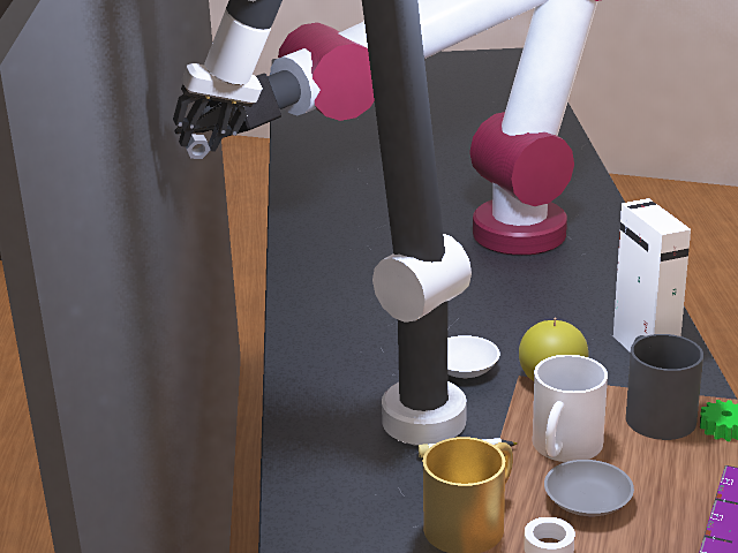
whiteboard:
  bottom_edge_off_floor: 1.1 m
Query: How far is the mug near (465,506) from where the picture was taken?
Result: Its depth is about 1.23 m.
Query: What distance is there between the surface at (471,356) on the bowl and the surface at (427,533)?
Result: Straight line: 0.34 m.
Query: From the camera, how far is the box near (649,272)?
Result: It's about 1.49 m away.
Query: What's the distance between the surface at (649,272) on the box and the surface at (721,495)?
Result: roughly 0.32 m
